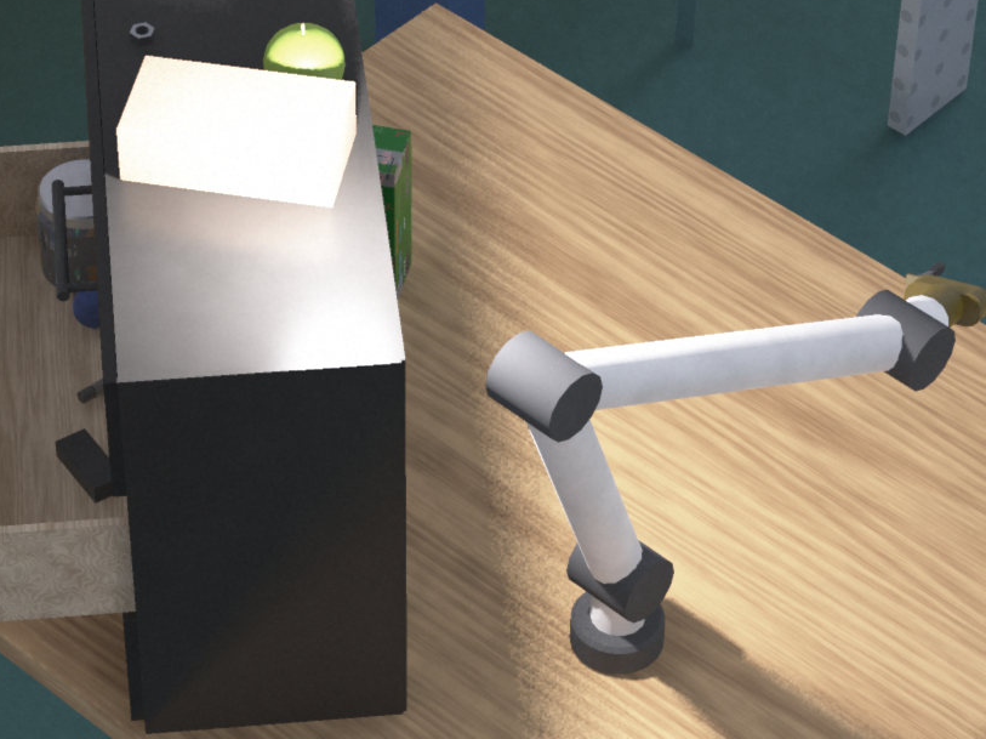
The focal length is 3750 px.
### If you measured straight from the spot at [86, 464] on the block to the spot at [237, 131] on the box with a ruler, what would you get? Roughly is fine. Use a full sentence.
A string stretched from the spot at [86, 464] on the block to the spot at [237, 131] on the box would measure 0.4 m.

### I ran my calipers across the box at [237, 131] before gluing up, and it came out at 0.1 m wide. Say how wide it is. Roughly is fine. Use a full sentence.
In reality, the box at [237, 131] is 0.1 m wide.

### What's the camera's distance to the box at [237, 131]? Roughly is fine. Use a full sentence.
The camera sees the box at [237, 131] at a depth of 2.8 m.

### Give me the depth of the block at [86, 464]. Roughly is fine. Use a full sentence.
The distance between the lens and the block at [86, 464] is 3 m.

